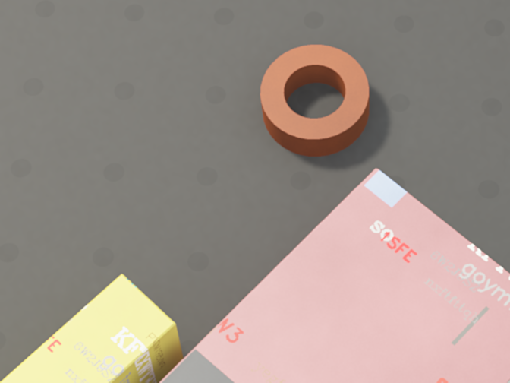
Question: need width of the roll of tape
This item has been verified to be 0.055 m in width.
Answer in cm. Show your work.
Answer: True size ≈ 5.5 cm (from the question)
So the width is 5.5 cm.
